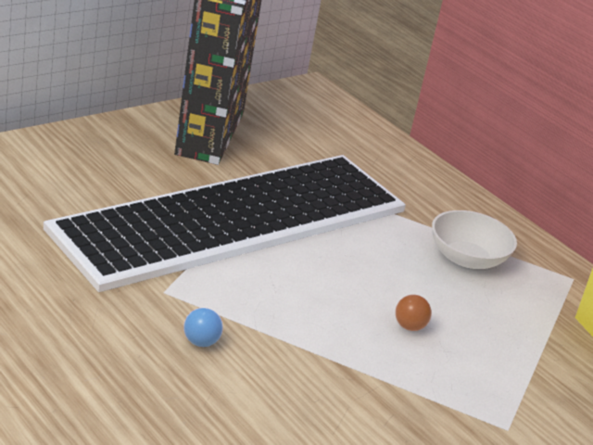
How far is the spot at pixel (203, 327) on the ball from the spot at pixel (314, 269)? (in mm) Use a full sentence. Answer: Taking depth into account, the spot at pixel (203, 327) on the ball and the spot at pixel (314, 269) are 217 millimeters apart.
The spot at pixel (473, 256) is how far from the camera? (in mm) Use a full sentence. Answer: The z-distance from the camera to the spot at pixel (473, 256) is 1437 millimeters.
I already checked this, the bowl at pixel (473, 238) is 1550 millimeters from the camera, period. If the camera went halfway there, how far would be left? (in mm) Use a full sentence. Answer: That comes to 775 millimeters.
